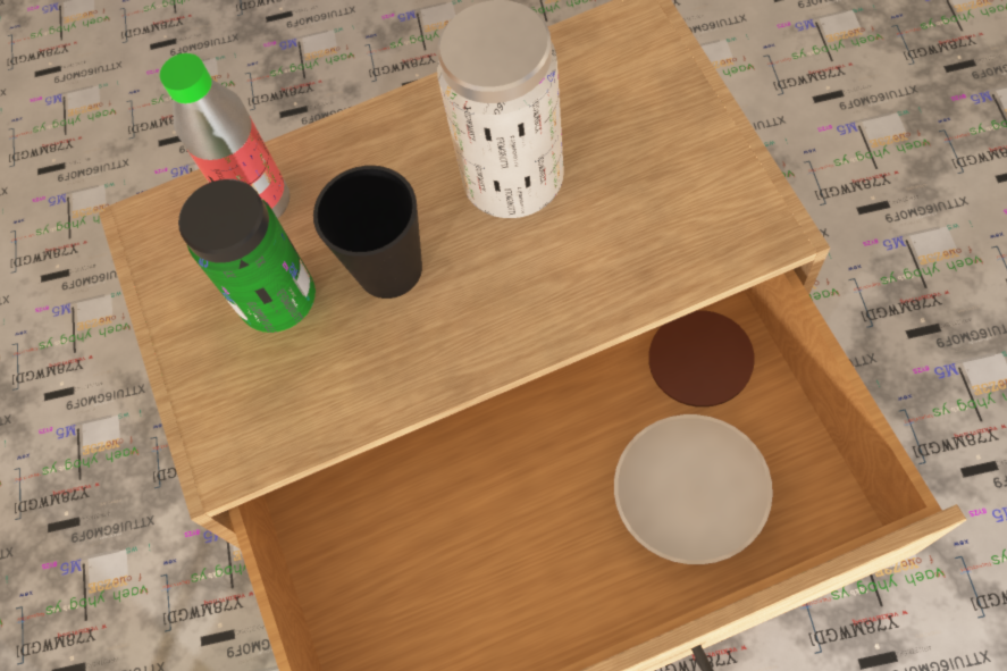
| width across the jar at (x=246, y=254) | 0.06 metres |
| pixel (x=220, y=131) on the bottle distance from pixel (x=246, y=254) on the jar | 0.1 metres |
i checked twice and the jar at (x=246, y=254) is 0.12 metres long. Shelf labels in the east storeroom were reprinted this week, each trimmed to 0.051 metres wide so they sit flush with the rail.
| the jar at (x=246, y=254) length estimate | 0.12 metres |
